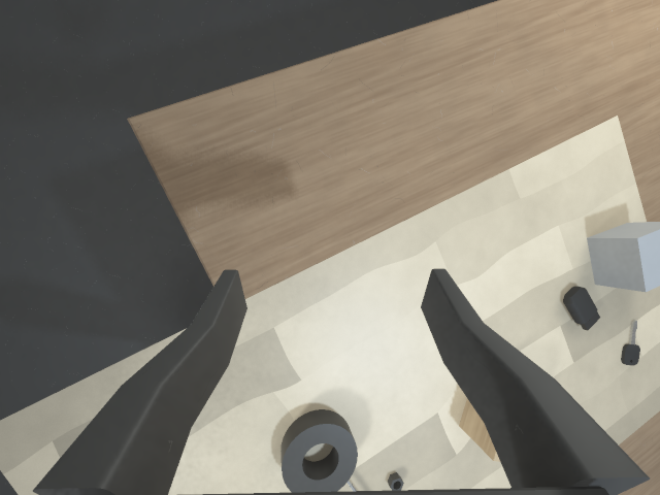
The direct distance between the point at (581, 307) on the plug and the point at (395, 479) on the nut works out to 11 in.
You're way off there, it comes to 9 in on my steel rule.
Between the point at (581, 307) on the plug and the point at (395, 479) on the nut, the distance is 9 in.
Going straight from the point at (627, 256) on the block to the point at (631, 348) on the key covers 5 in.
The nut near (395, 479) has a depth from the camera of 8 in.
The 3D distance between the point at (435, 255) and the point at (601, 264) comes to 7 in.
